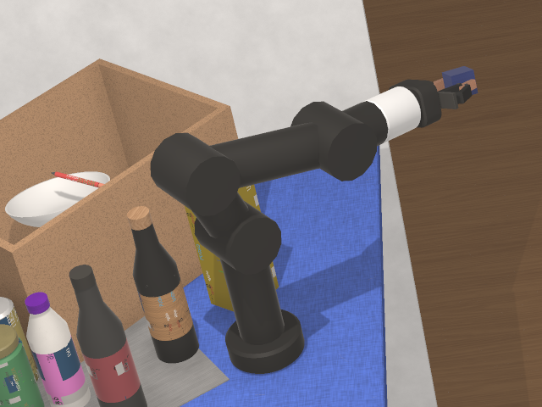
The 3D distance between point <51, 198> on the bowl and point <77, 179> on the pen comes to 9 centimetres.
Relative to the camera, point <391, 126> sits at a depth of 214 centimetres.
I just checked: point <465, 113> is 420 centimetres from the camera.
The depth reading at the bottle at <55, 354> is 214 centimetres.
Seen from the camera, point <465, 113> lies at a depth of 420 centimetres.
